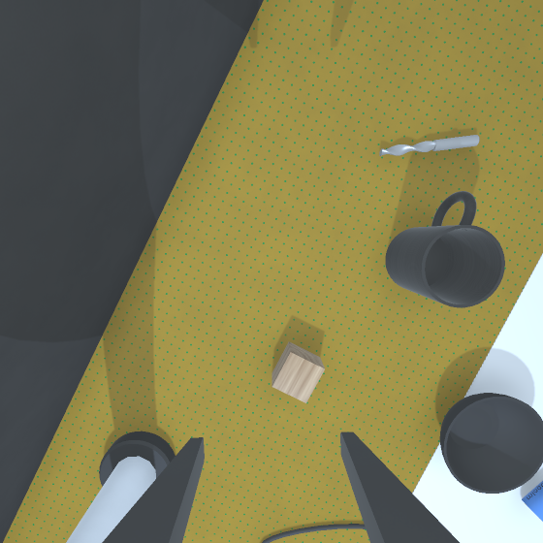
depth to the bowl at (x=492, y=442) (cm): 41.1
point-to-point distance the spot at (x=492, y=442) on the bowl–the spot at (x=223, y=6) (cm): 55.7
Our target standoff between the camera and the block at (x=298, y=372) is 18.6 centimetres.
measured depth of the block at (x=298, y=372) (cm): 37
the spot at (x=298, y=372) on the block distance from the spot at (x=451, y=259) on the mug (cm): 21.9
